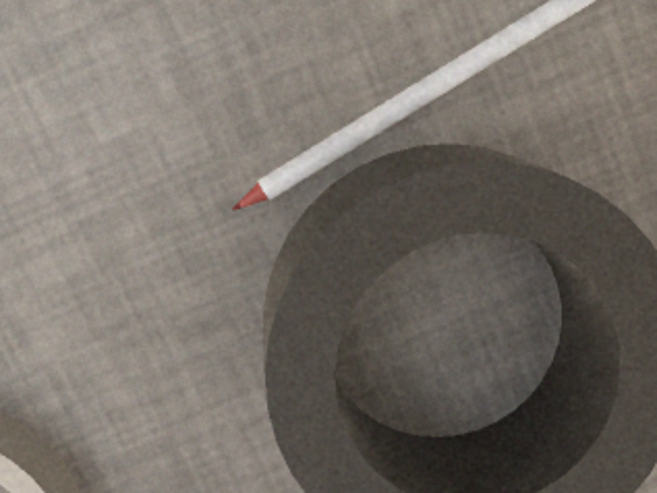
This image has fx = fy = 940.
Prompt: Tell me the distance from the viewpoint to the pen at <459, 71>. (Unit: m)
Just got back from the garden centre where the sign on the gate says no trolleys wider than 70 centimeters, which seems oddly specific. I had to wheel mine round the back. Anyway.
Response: 0.276 m.

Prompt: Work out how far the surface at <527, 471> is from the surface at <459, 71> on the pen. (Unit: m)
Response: 0.116 m.

